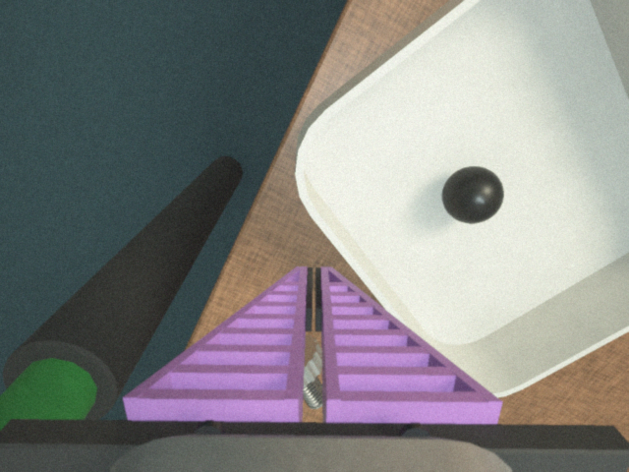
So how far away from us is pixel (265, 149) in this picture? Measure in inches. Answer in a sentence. Along the camera's viewing axis, pixel (265, 149) is 41.2 inches out.
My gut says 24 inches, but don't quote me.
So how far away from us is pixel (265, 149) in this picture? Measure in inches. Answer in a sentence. Along the camera's viewing axis, pixel (265, 149) is 41.2 inches out.
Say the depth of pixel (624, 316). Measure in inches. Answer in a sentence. Pixel (624, 316) is at a depth of 10.7 inches.
